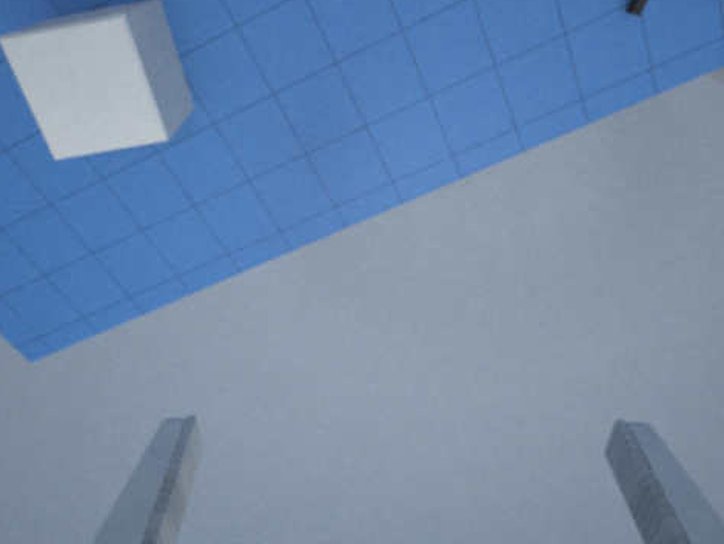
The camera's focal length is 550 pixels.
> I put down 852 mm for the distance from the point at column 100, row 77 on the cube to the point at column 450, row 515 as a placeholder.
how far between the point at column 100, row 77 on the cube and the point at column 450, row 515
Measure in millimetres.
1715 mm
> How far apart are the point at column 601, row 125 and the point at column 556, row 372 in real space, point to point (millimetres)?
618 mm
